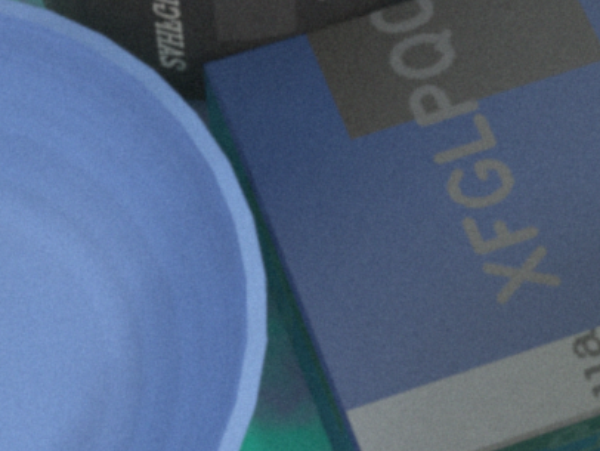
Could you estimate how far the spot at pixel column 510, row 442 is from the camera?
29.6 centimetres
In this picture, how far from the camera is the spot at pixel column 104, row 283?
33.1 centimetres
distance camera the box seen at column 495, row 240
31.2 centimetres
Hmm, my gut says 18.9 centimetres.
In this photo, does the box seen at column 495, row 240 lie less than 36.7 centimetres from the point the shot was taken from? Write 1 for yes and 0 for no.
1
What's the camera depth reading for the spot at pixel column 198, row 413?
30.6 centimetres
